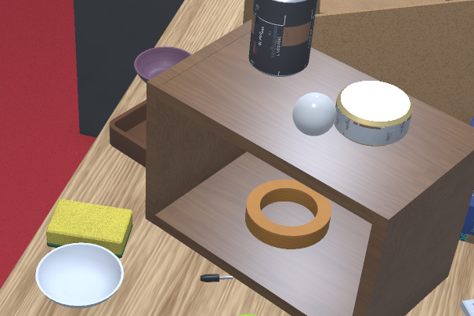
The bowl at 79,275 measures 11.1 cm across.
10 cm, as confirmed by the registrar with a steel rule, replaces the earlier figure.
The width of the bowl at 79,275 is 10 cm.
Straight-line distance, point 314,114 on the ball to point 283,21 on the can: 11.9 cm.
